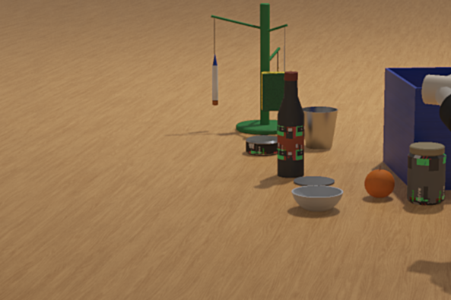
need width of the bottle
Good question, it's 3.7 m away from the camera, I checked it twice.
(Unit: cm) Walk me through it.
Distance from the camera = 370.0 cm (as stated)
Edges: (277, 124), (303, 124)
Apparent span = 303 - 277 = 26 px
Focal length ≈ 1300 px
True span = distance from the camera * apparent span / focal length = 370.0 * 26 / 1300 = 7.4 cm
